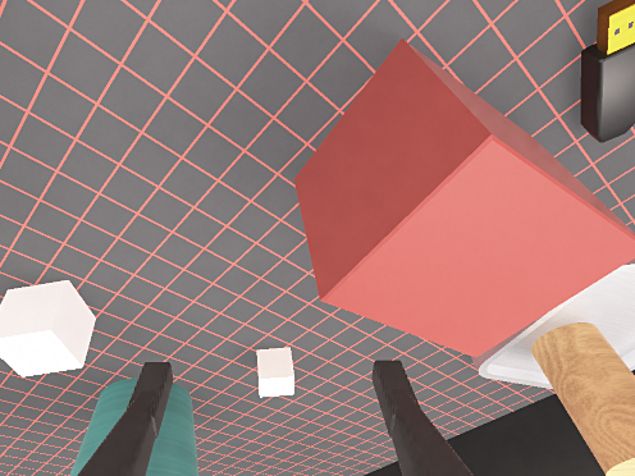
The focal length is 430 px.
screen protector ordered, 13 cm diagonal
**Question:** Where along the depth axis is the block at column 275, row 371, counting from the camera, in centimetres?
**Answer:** 22.4

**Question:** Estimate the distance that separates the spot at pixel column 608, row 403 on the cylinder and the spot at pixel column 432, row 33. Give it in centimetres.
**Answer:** 19.9

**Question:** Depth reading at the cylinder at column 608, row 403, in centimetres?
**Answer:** 22.4

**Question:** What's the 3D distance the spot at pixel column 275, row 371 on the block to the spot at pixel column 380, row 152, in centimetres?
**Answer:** 14.6

